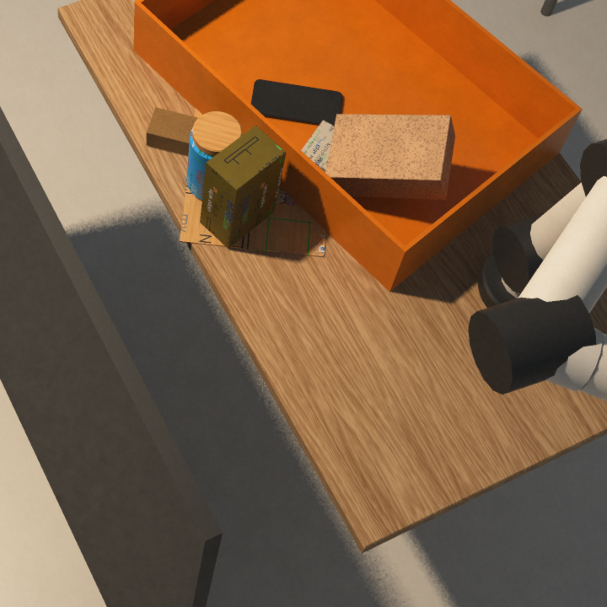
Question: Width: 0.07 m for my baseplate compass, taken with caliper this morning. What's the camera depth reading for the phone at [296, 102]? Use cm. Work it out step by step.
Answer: Physical size ≈ 14.6 cm
Edge pixels: (252, 96), (341, 110)
Apparent size = √((341 - 252)² + (110 - 96)²) = 90 px
Focal length ≈ 1300 px
Distance from the camera = focal length · physical size / apparent size = 1300 · 14.6 / 90 = 210.9 cm
